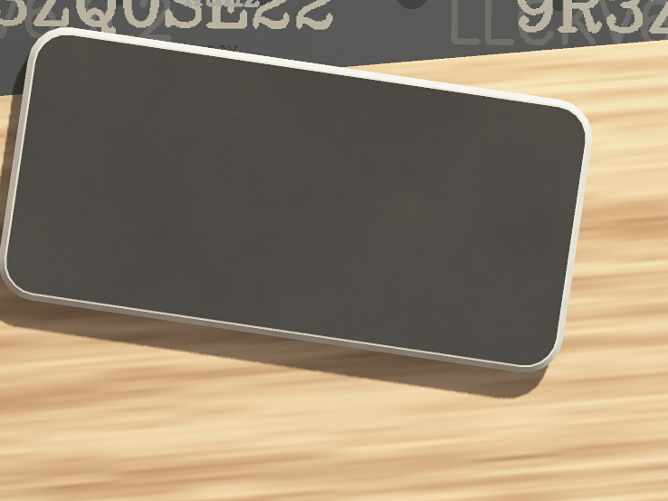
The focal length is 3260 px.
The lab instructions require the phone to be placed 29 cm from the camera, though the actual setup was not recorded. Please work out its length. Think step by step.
Distance from the camera ≈ 84.1 cm
Edges: (14, 158), (576, 241)
Apparent size = √((576 − 14)² + (241 − 158)²) = 568 px
Real size = distance from the camera × apparent size / focal length = 84.1 × 568 / 3260 = 14.7 cm
